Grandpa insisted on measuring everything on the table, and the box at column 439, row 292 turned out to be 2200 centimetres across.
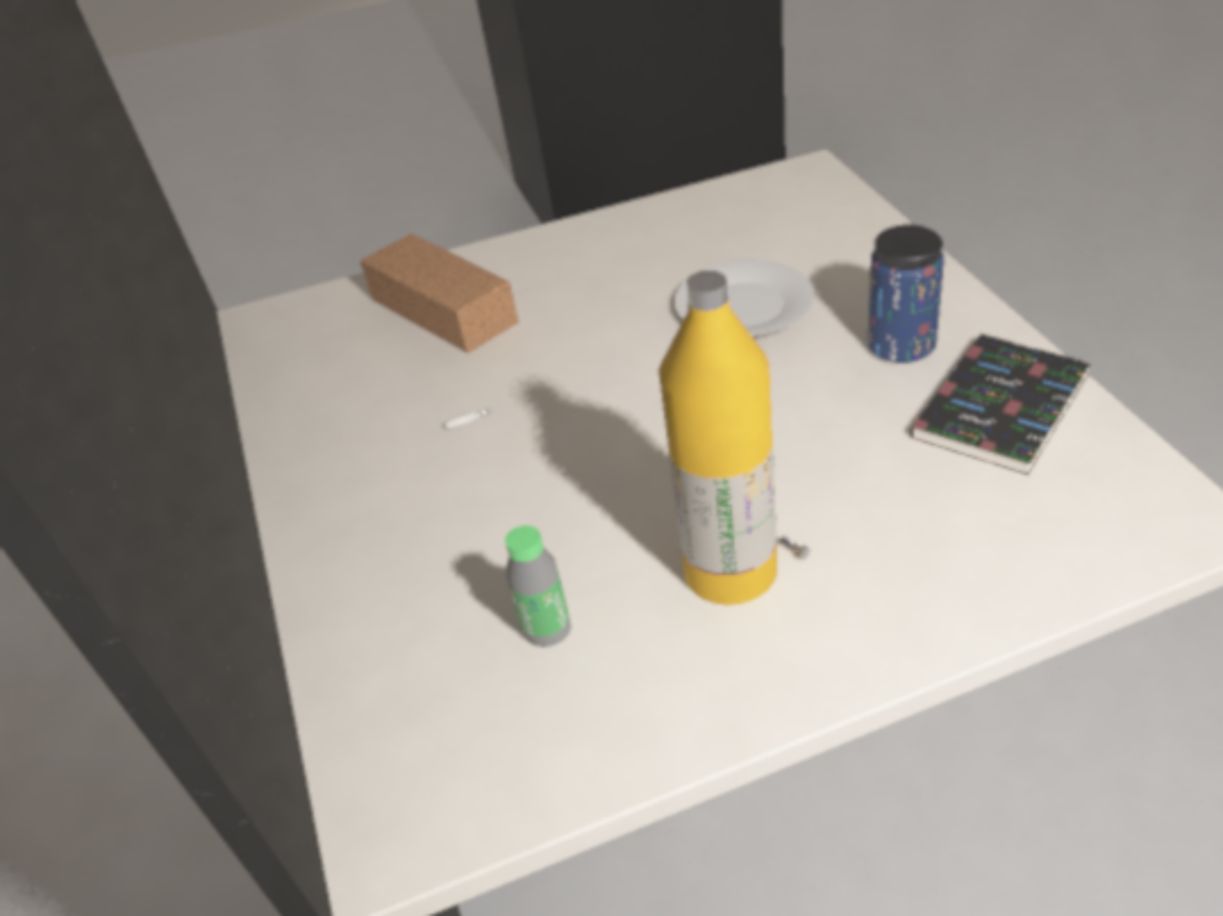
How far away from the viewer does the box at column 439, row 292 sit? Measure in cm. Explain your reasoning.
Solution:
2200 centimetres can't be right, so I'll go by the picture.
Actual span ~ 9.8 cm
Opposite edges: (420, 326), (456, 255)
Span in the image = sqrt((456 - 420)**2 + (326 - 255)**2) = 80 px
Focal length ~ 1100 px
Distance from the camera = focal length * actual span / span in the image = 1100 * 9.8 / 80 = 134.8 cm
